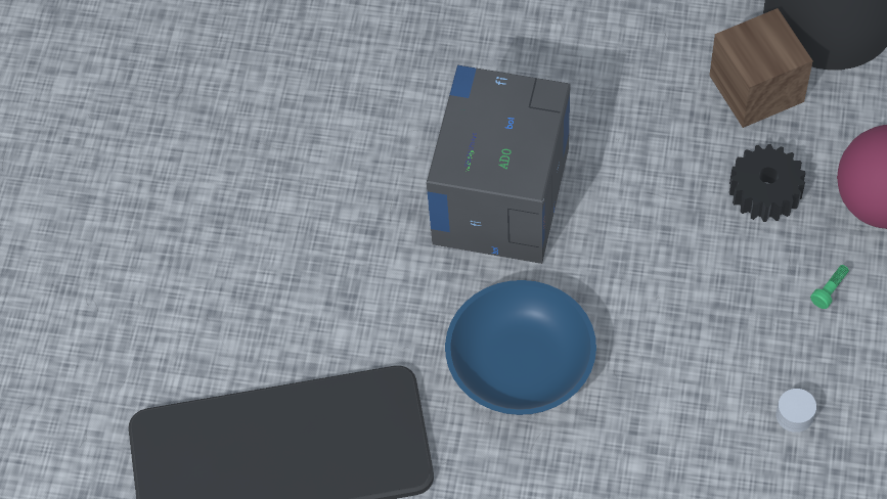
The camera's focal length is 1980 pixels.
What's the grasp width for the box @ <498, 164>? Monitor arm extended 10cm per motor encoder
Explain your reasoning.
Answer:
Depth ≈ 106.0 cm
Opposite edges: (433, 152), (561, 174)
Apparent size = √((561 − 433)² + (174 − 152)²) = 130 px
Actual size = depth × apparent size ÷ focal length = 106.0 × 130 ÷ 1980 = 7.0 cm
